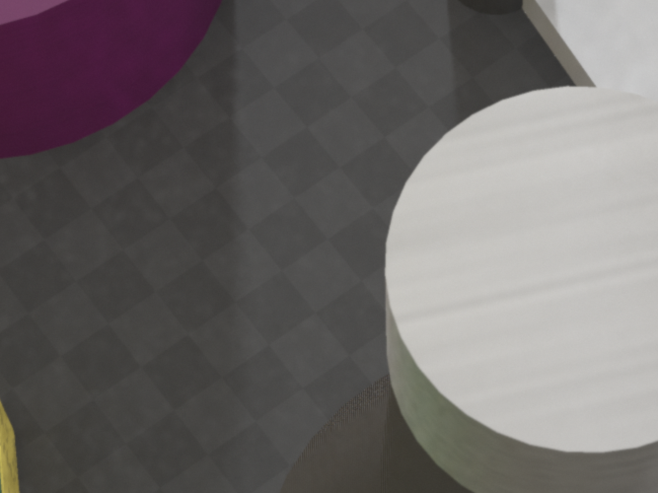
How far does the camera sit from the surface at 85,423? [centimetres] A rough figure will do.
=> Maybe 43 cm.
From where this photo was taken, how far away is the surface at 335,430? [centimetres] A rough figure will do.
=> Approximately 27 cm.
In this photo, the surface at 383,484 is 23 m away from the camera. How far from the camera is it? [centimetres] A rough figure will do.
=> 23 m can't be right. It looks like about 23 cm.
